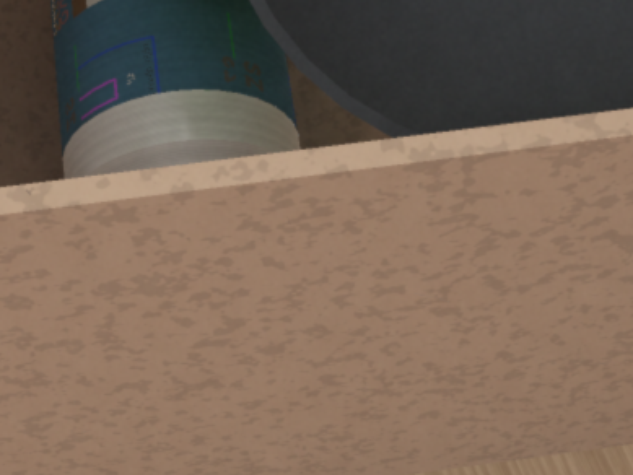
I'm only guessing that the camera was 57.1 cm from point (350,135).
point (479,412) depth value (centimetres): 36.9
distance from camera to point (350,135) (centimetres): 45
